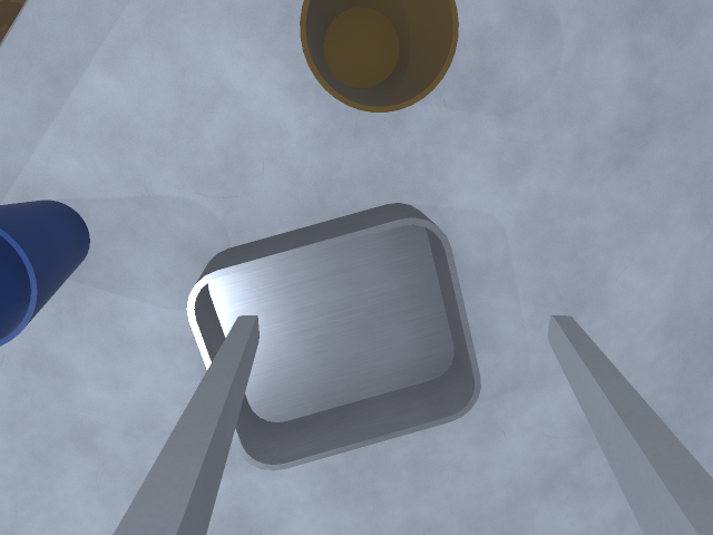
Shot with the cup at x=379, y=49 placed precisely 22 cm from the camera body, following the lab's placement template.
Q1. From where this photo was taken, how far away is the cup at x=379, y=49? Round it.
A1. 22 cm.

